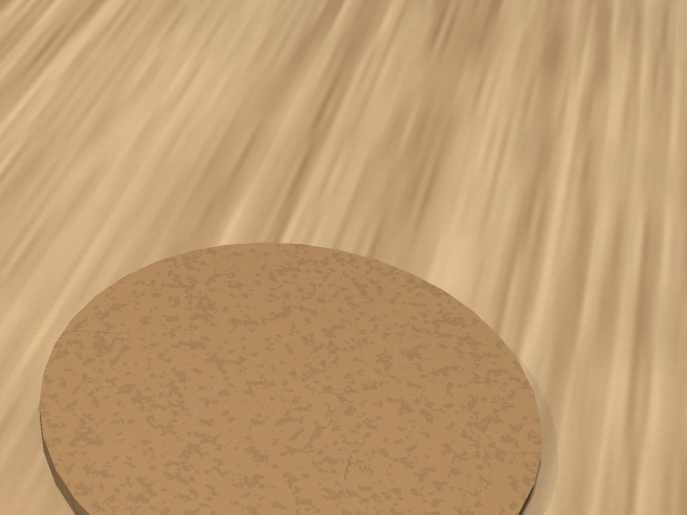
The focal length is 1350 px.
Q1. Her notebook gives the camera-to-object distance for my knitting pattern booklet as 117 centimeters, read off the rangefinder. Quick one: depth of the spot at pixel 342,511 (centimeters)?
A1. 22.6 centimeters

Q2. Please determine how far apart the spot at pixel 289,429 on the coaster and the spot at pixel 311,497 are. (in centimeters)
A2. 1.6 centimeters

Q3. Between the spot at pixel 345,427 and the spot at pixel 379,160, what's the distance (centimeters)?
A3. 9.2 centimeters

